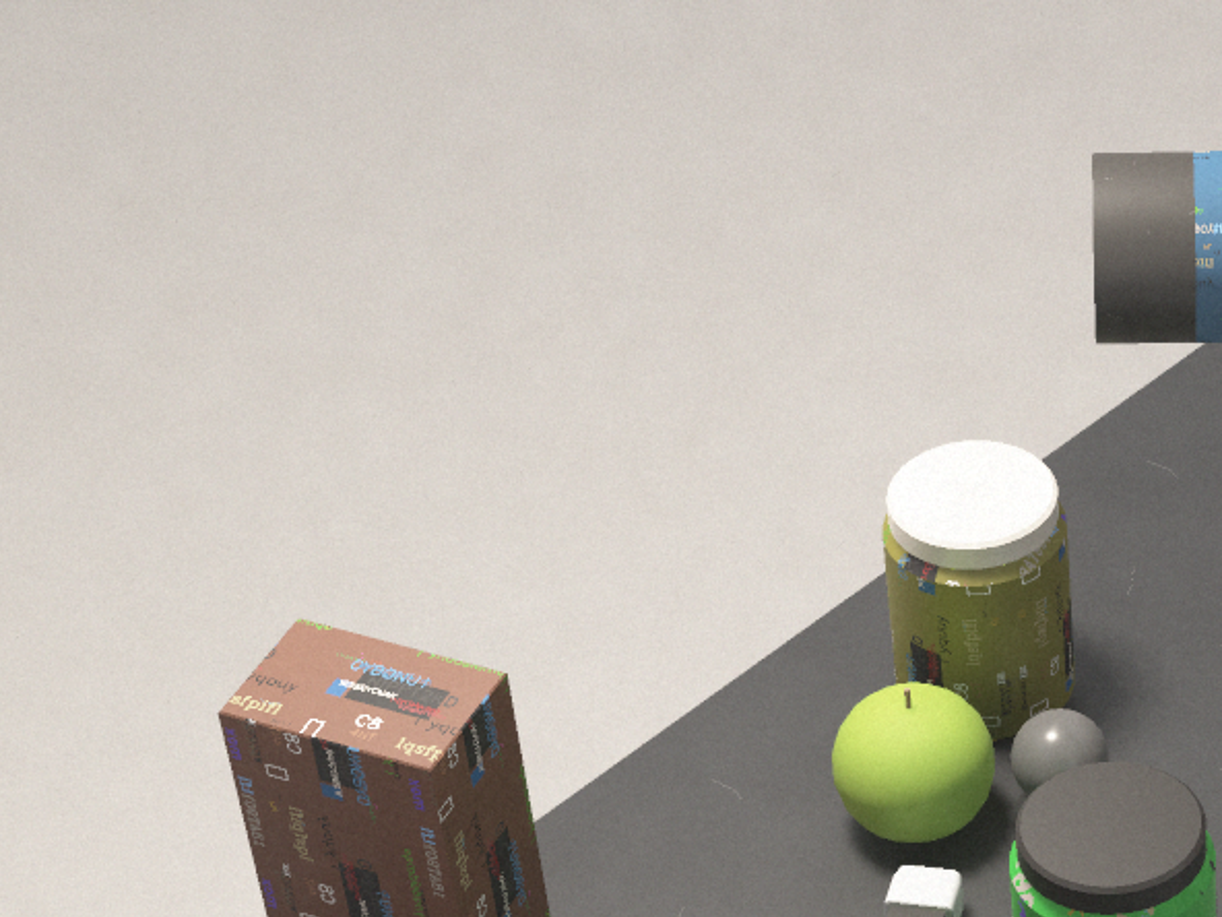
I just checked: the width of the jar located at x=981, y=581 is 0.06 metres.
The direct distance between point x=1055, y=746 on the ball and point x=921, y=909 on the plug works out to 0.07 metres.
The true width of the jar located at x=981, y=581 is 0.06 metres.
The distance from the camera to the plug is 1.34 metres.
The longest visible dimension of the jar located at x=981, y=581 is 0.1 metres.
